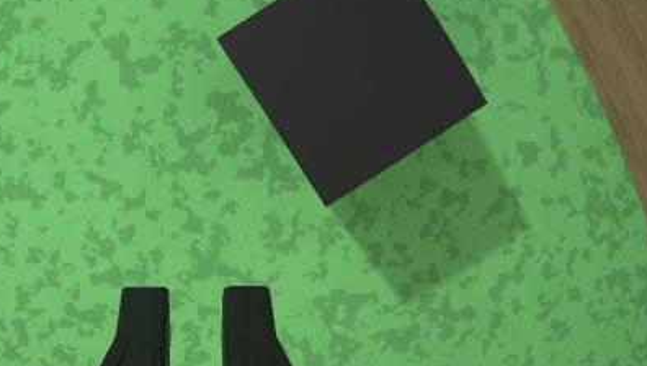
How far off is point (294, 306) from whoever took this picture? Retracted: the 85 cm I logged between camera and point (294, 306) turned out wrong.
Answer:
18.3 cm.
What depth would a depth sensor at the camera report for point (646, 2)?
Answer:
106.2 cm.
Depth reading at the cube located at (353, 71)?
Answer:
13.4 cm.
